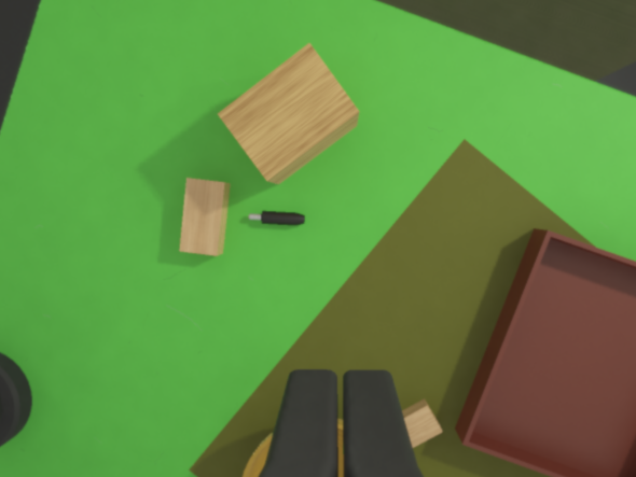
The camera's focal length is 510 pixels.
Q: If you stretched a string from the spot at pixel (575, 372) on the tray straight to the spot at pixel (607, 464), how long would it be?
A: Straight line: 84mm.
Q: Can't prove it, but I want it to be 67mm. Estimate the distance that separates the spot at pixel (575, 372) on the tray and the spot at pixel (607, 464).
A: Estimated: 84mm.
